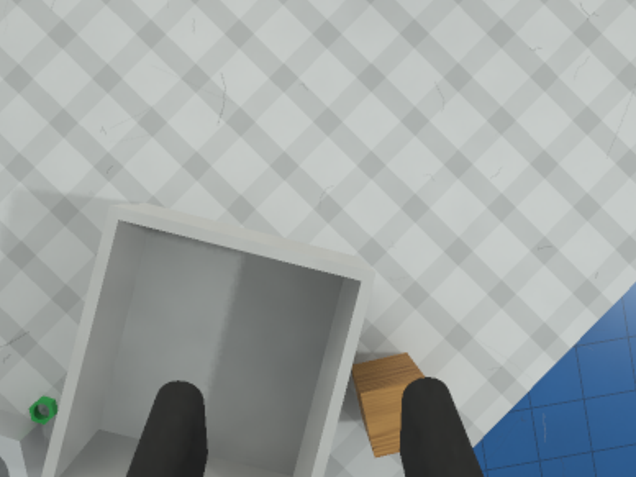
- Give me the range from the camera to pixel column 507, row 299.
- About 26.3 cm from the camera.
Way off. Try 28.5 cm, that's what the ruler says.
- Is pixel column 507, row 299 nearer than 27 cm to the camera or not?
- No
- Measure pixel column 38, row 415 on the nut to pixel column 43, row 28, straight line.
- It comes to 18 cm.
